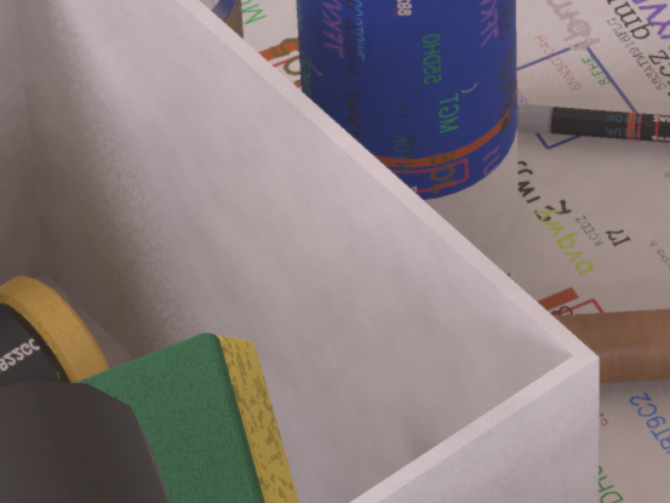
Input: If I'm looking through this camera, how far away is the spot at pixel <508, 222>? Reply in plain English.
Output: Relative to the camera, the spot at pixel <508, 222> sits at a depth of 203cm.
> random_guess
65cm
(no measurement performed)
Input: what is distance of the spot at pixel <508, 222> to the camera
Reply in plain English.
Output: The depth at the spot at pixel <508, 222> is 203cm.
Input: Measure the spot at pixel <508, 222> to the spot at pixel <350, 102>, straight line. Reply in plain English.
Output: Measured point to point, the spot at pixel <508, 222> and the spot at pixel <350, 102> are 10cm apart.
